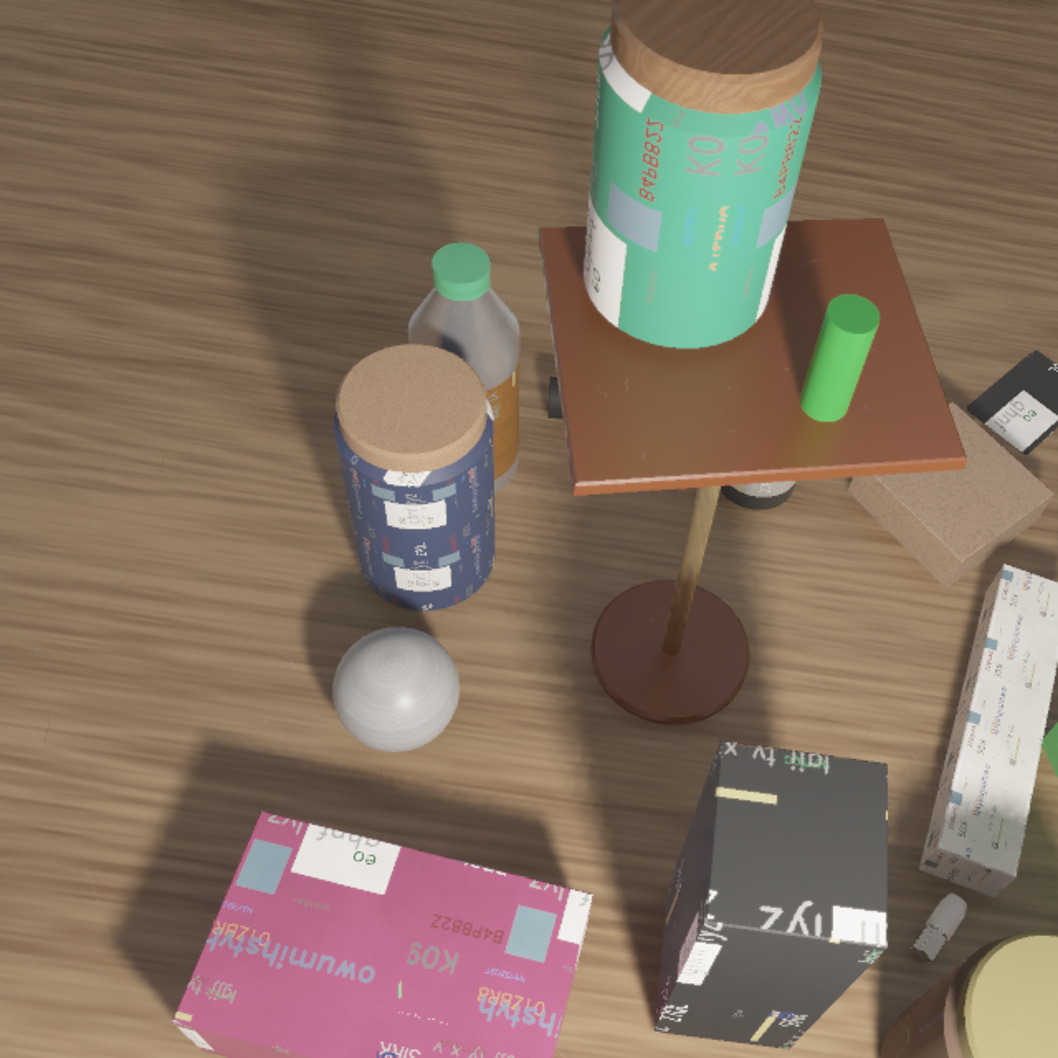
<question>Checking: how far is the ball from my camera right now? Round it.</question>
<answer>The camera is 63 centimeters from the ball.</answer>
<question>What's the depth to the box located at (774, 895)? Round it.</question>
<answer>I'd estimate 47 centimeters.</answer>
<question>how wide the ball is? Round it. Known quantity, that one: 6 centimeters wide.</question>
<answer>According to the information above, 6 centimeters.</answer>
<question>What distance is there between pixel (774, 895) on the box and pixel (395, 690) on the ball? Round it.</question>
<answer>It comes to 24 centimeters.</answer>
